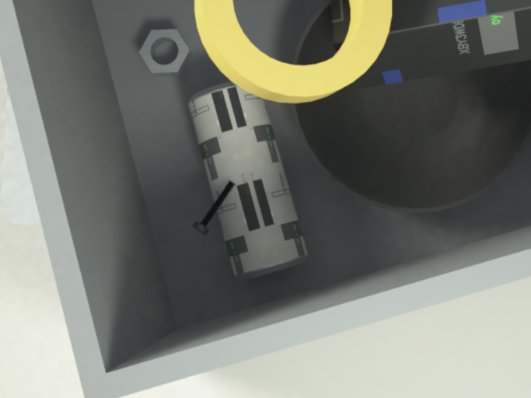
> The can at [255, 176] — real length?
about 133 mm
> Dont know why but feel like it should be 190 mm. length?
about 133 mm
